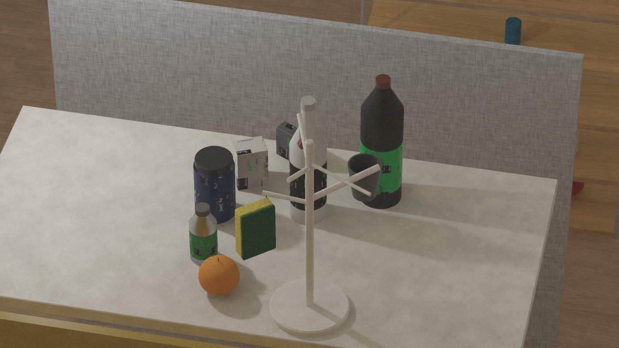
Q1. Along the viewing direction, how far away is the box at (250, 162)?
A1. It's about 536 cm away.

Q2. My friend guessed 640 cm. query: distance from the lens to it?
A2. Estimated at 536 cm.

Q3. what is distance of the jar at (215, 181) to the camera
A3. About 524 cm from the camera.

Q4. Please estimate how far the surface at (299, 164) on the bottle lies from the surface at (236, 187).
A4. It comes to 24 cm.

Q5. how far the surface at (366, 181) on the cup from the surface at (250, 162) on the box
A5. Just about 43 cm.

